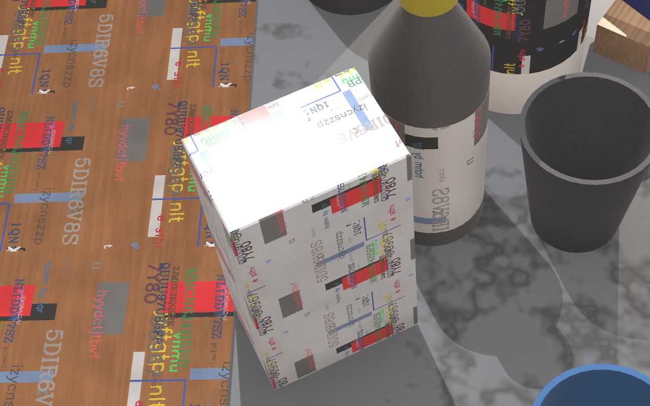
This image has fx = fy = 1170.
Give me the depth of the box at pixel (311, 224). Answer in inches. 21.2 inches.
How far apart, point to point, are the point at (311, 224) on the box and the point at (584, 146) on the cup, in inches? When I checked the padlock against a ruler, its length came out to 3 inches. 8.8 inches.
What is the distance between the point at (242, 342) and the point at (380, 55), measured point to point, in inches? 7.6 inches.
